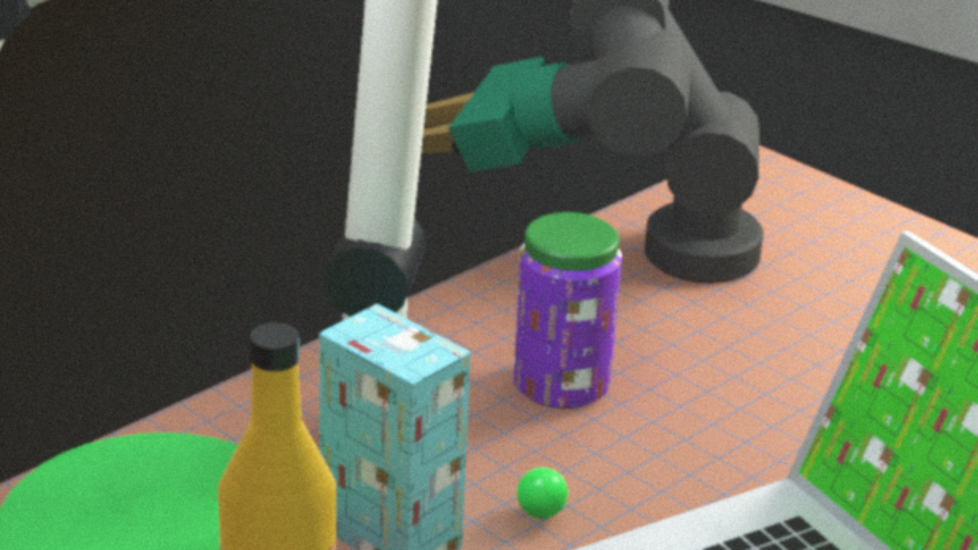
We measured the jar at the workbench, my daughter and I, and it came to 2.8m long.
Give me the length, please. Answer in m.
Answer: About 0.16m, going by the photo. Is 2.8m a typo?
